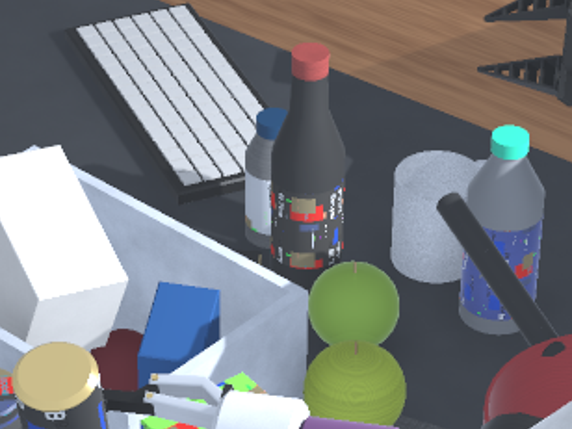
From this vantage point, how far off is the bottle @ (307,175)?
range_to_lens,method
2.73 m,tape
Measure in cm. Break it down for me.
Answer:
Depth = 273.0 cm (from the question)
No estimate is needed, so the answer is 273.0 cm.
